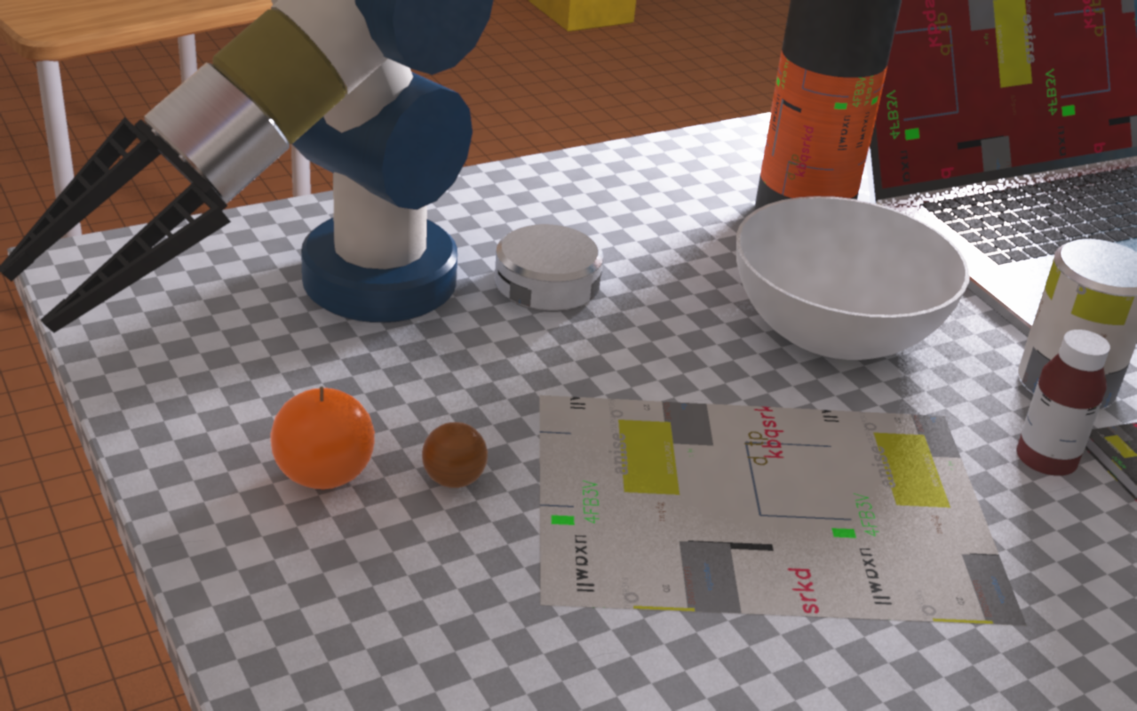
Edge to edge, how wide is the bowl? roughly 17.6 centimetres
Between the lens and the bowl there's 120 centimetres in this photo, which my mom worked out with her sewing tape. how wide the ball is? roughly 4.3 centimetres
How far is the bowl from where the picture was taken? 120 centimetres
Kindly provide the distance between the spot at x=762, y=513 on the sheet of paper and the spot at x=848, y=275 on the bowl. roughly 31.4 centimetres
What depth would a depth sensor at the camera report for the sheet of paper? roughly 96.3 centimetres
